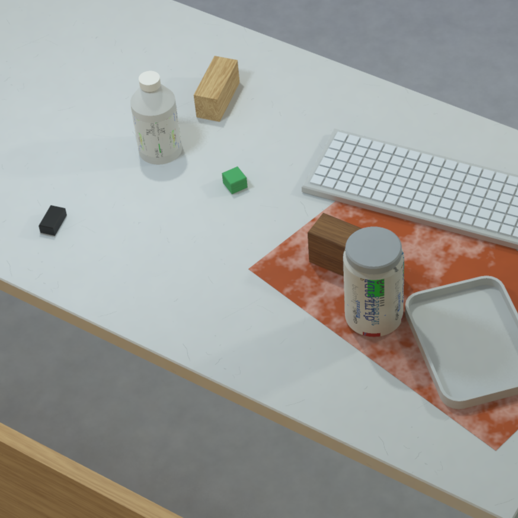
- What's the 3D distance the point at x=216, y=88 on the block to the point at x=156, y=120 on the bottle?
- 0.14 meters.
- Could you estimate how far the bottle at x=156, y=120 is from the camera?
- 2.11 meters.
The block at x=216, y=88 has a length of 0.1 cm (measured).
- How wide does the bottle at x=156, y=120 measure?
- 0.06 meters.
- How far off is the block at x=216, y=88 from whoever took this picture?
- 2.22 meters.
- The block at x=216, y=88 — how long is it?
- I think there's been a mix-up: it looks like 0.1 meters, not 0.1 cm.
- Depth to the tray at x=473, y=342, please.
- 1.94 meters.
